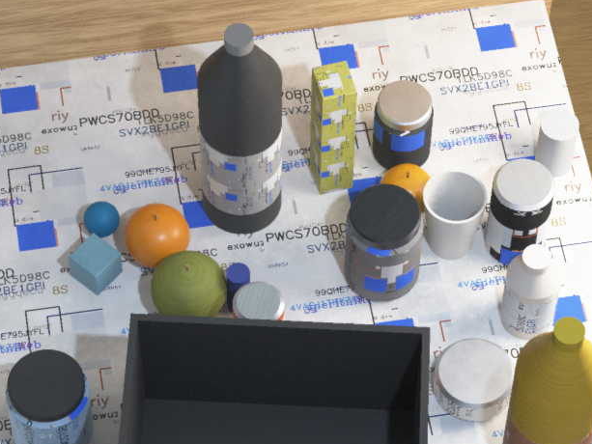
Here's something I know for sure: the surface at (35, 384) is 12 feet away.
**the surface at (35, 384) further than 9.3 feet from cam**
Yes

